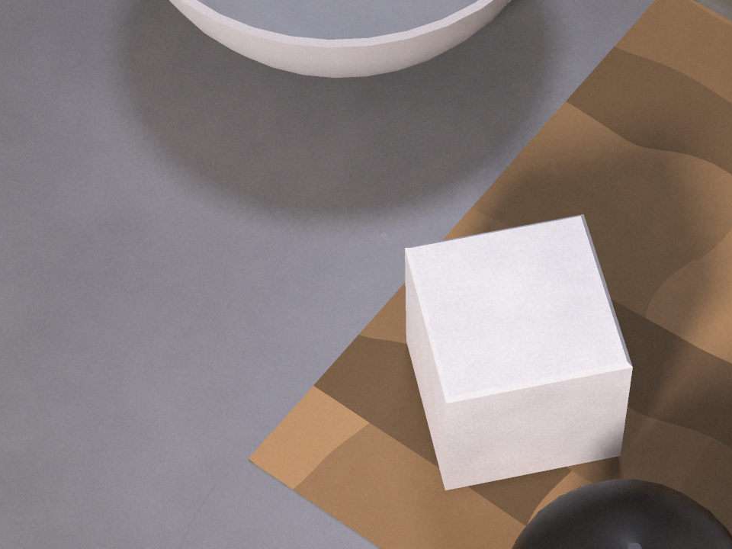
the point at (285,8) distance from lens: 76.5 cm.
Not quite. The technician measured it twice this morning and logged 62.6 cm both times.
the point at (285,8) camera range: 62.6 cm.
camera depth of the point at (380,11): 62.5 cm.
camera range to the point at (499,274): 53 cm.
